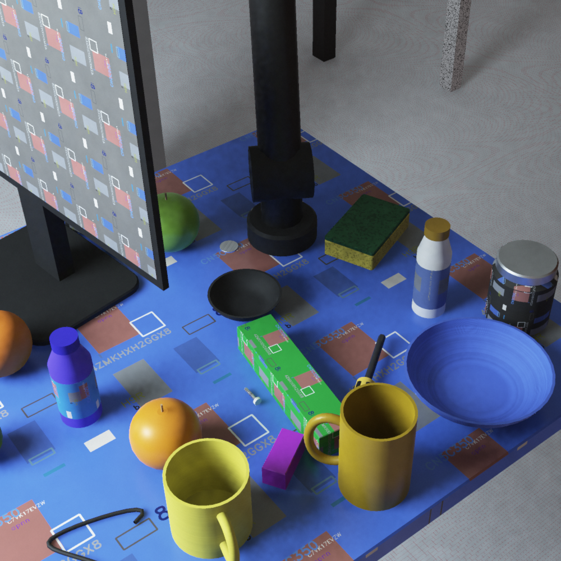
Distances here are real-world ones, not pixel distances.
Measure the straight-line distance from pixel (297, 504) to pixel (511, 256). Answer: about 15.5 inches
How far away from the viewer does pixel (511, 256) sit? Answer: about 43.9 inches
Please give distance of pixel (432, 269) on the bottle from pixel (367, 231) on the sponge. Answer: about 6.3 inches
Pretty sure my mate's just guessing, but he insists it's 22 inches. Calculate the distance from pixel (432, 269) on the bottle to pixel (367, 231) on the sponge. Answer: about 6.3 inches
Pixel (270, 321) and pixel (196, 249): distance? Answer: about 8.6 inches
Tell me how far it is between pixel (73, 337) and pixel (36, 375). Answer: about 6 inches
